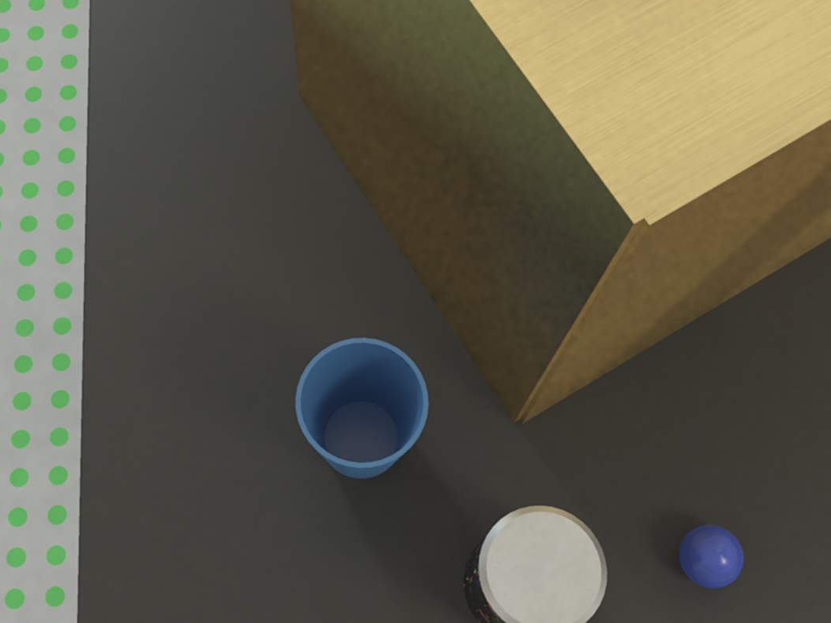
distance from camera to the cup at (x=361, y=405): 809mm
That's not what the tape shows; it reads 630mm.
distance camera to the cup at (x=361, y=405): 630mm
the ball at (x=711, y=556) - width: 30mm
